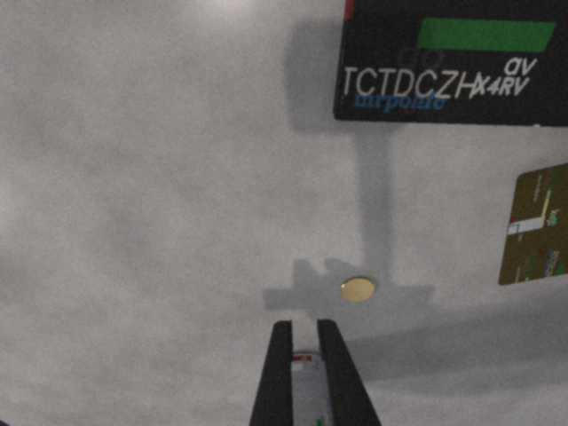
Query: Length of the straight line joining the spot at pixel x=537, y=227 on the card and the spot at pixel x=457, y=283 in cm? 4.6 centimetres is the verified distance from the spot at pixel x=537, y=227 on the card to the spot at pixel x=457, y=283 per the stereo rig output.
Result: 4.6 cm
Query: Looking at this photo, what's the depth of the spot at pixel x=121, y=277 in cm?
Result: 15.1 cm
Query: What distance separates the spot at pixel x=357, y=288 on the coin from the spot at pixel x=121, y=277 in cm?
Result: 12.9 cm
